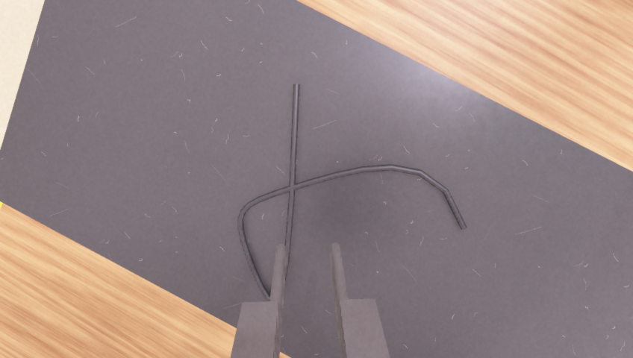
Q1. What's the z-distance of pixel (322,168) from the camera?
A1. Estimated at 23 centimeters.

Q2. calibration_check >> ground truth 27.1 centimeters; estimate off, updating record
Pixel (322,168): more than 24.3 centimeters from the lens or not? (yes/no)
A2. yes

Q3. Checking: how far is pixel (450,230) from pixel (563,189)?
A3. Straight line: 9 centimeters.

